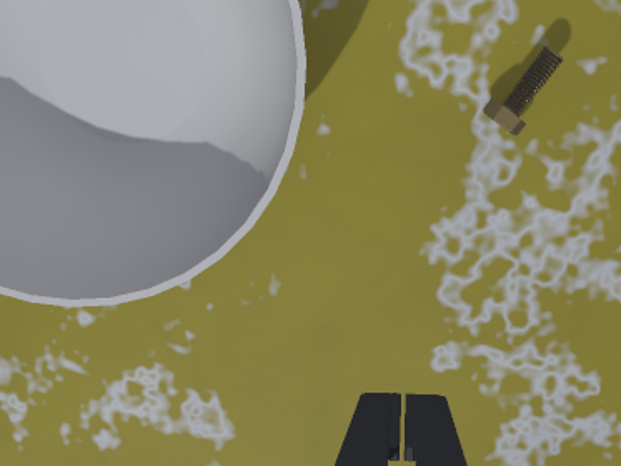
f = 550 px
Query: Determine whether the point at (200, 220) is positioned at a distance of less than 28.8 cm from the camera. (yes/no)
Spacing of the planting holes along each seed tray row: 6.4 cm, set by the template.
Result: Yes.
